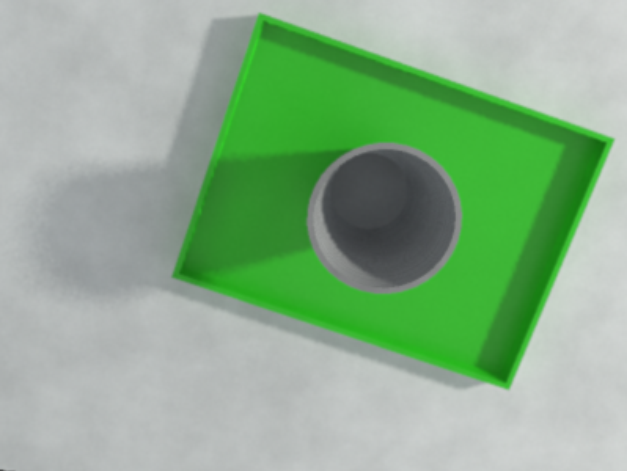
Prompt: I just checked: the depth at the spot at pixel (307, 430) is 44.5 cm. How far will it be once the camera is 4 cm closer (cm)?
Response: Going by the figure you gave, it's 40.5 cm.

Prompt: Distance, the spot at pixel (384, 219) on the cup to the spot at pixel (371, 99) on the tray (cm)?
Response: 7.4 cm

